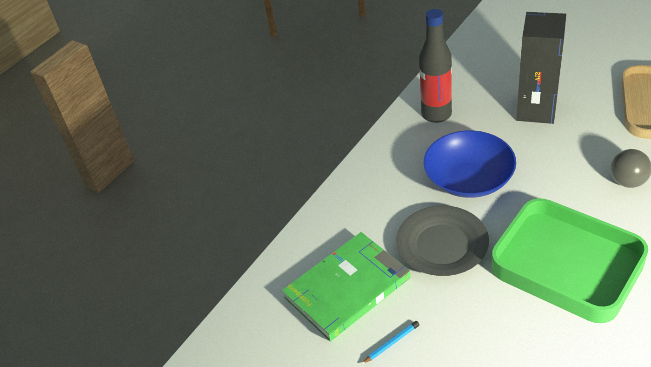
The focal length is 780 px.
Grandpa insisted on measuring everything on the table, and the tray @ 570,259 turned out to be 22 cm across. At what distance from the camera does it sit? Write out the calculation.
Actual size ~ 22.0 cm (as stated)
Edges: (507, 228), (632, 286)
Apparent size = sqrt((632 - 507)**2 + (286 - 228)**2) = 138 px
Distance from the camera = focal length * actual size / apparent size = 780 * 22.0 / 138 = 124.3 cm
